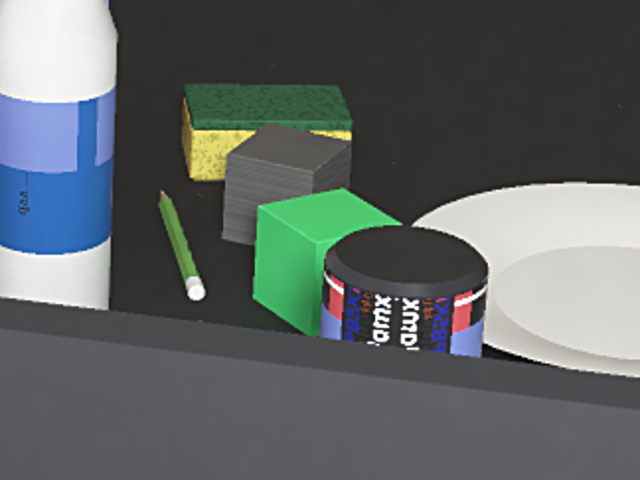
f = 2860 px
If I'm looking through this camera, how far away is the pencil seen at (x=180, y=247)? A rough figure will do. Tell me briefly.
Maybe 142 centimeters.
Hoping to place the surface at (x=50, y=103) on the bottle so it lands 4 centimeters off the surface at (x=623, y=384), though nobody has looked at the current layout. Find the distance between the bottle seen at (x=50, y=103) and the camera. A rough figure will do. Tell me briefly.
It's 129 centimeters away.
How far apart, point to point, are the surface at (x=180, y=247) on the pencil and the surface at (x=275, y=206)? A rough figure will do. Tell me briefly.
Around 7 centimeters, point to point.
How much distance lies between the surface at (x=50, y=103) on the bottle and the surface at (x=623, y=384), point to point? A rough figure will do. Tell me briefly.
It's about 57 centimeters.
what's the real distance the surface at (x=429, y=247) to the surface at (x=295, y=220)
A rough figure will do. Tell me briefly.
roughly 21 centimeters
